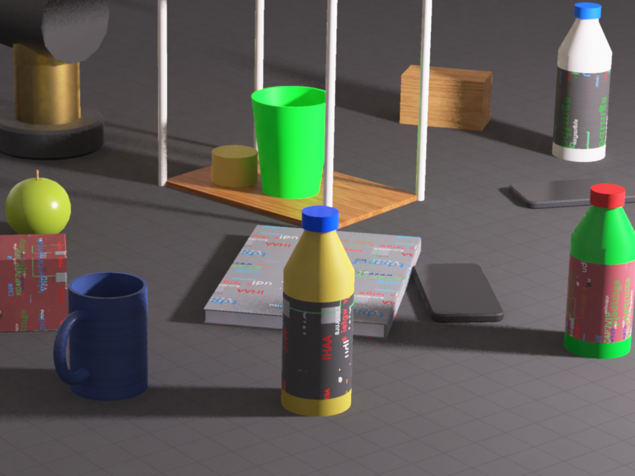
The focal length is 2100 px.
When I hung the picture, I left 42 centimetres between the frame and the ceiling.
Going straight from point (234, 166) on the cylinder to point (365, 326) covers 44 centimetres.
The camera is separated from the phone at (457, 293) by 198 centimetres.
